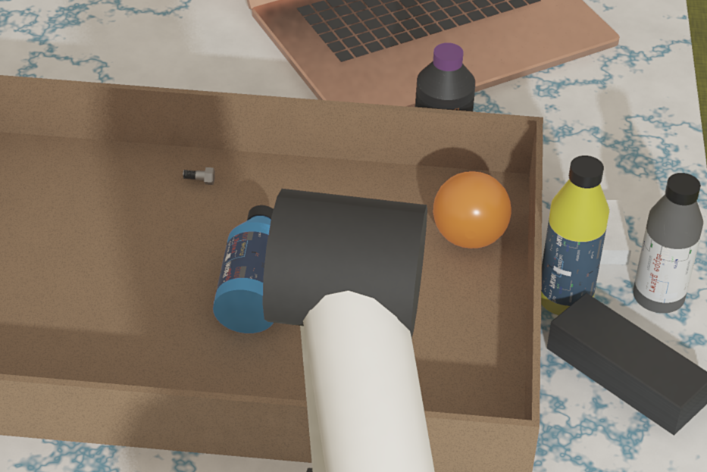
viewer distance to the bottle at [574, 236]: 142 cm
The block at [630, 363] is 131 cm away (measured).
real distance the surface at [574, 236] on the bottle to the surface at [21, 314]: 48 cm
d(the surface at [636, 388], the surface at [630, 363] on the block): 2 cm
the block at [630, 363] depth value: 131 cm
